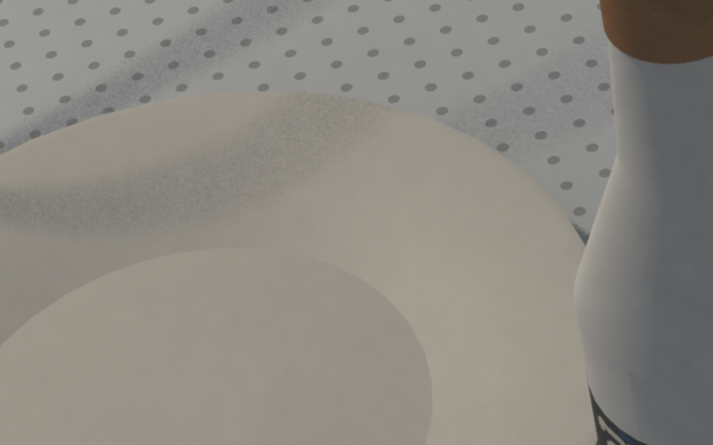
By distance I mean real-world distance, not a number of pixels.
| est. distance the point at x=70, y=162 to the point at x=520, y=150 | 13.8 cm. |
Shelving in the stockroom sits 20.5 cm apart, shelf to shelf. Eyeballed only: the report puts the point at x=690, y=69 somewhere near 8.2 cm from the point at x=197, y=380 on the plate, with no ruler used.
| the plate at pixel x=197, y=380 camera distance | 78.5 cm. |
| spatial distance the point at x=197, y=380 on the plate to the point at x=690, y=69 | 28.8 cm. |
